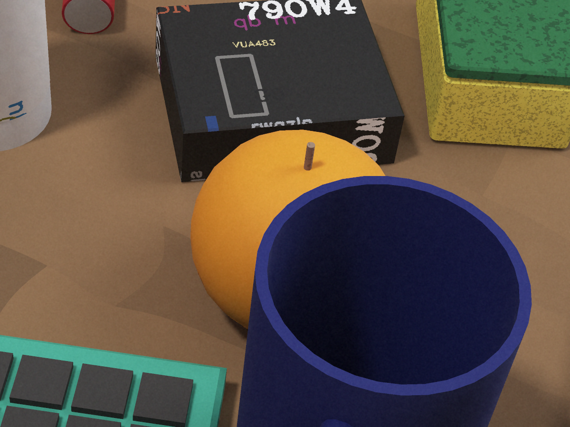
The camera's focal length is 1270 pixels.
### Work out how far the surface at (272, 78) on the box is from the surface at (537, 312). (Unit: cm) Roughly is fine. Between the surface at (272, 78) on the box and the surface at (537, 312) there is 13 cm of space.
13 cm

